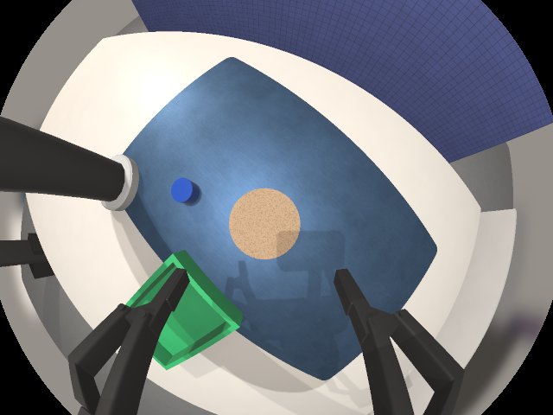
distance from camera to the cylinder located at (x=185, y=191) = 199 mm
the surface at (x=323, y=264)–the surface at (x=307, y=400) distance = 297 mm
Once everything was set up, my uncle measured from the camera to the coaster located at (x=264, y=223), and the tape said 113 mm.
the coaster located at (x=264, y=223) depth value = 113 mm
